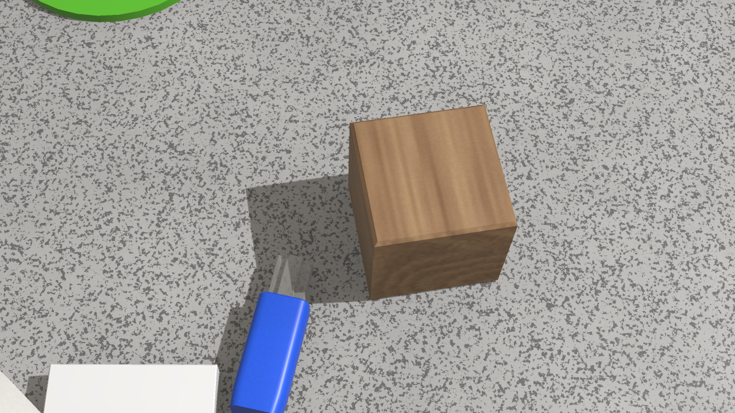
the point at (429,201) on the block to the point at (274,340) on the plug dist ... 6.6 centimeters.
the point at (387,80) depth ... 38 centimeters.
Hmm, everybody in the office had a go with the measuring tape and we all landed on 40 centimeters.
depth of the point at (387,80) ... 40 centimeters.
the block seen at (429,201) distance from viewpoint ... 32.3 centimeters.
